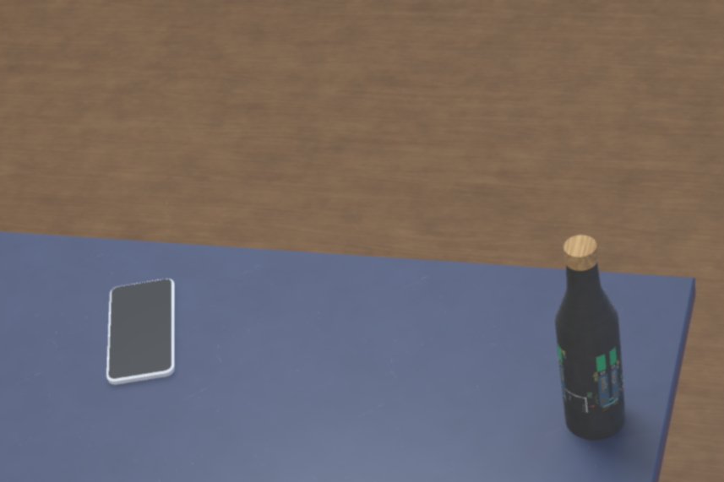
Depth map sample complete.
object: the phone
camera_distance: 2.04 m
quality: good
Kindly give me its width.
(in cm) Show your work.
Depth ≈ 204.0 cm (as stated)
Endpoints: (108, 331), (174, 331)
Apparent size = 174 - 108 = 66 px
Focal length ≈ 1840 px
Physical size = depth * apparent size / focal length = 204.0 * 66 / 1840 = 7.3 cm
